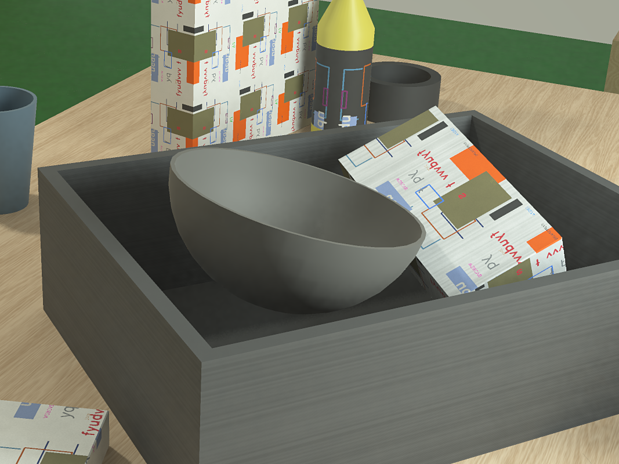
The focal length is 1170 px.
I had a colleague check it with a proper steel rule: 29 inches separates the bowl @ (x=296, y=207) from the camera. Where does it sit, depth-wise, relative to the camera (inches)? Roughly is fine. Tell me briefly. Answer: The z-distance from the camera to the bowl @ (x=296, y=207) is 29 inches.
